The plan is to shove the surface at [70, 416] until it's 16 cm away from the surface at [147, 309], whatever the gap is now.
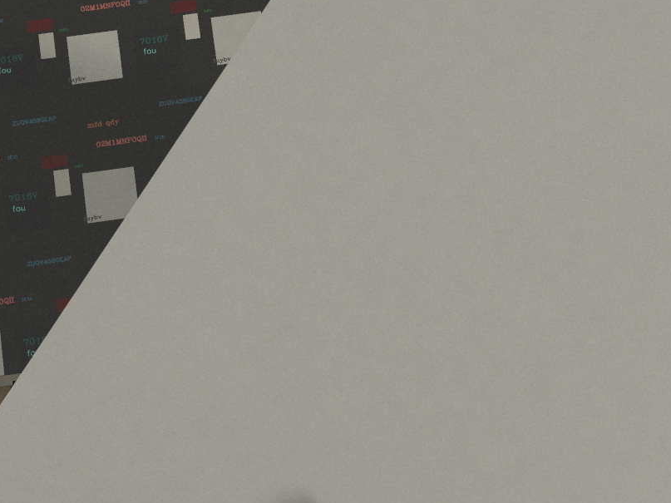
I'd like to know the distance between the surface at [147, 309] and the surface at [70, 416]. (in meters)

About 0.028 metres.

